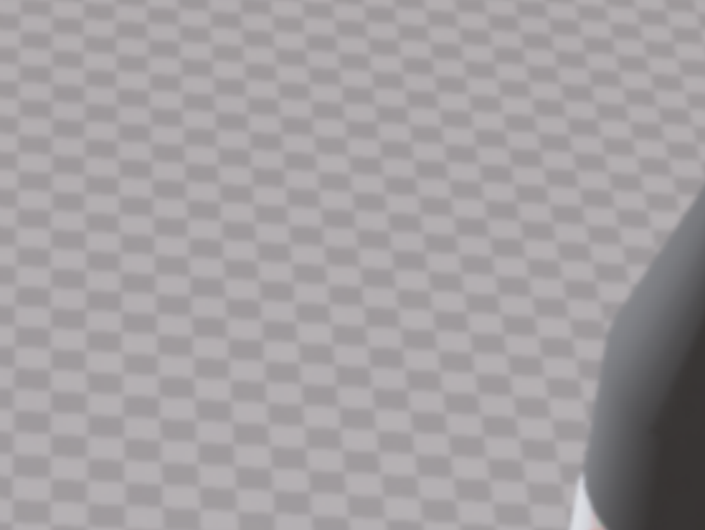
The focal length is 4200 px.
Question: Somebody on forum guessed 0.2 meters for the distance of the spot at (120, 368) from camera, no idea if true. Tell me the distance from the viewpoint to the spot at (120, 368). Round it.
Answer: around 3.1 meters

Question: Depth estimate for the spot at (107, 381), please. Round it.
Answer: around 3 meters

